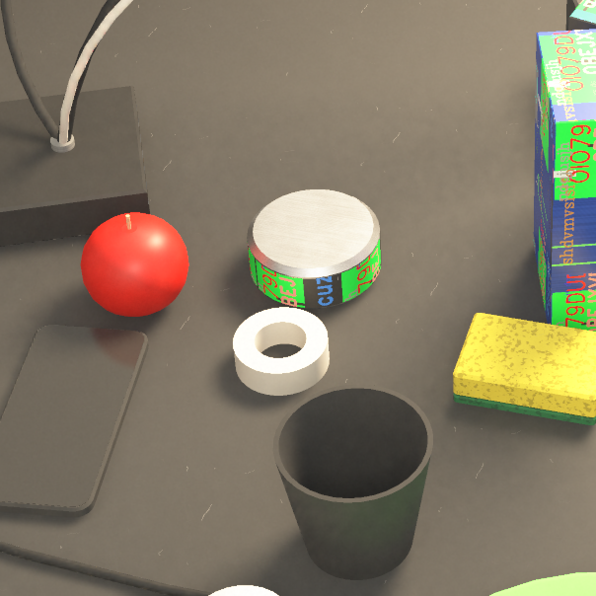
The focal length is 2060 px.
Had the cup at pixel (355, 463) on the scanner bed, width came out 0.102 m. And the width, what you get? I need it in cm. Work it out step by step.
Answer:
Actual size ≈ 10.2 cm (given)
So the width is 10.2 cm.
